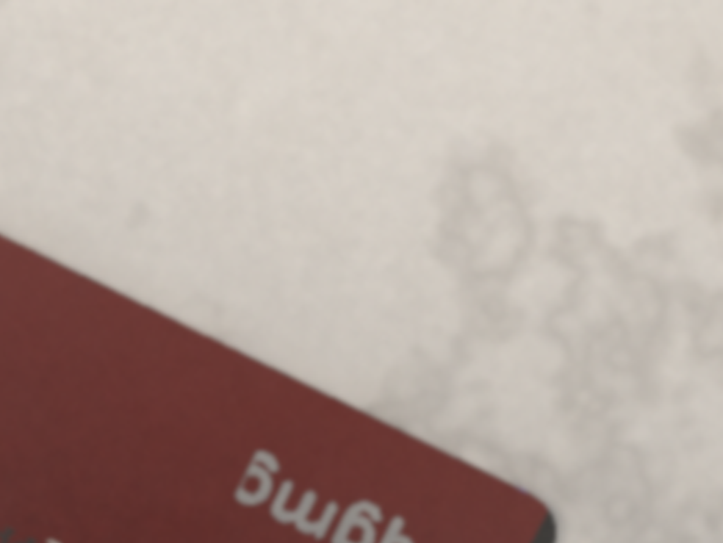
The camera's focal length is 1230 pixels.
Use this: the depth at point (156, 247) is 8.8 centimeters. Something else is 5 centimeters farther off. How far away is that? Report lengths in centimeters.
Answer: 13.8
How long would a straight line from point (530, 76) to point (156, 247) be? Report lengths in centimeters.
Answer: 2.9
